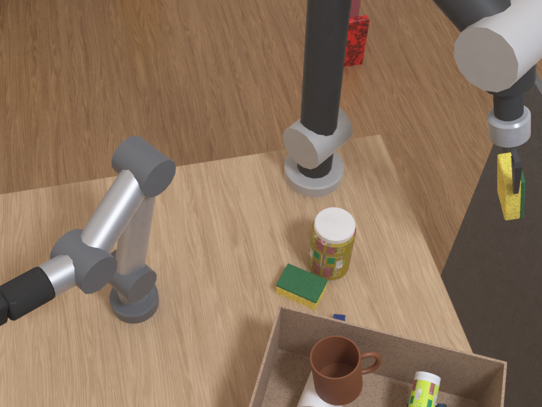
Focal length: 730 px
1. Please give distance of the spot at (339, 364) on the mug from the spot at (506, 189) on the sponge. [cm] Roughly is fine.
43 cm
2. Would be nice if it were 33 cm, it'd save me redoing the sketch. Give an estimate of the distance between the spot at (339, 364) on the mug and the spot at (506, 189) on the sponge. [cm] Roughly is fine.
43 cm
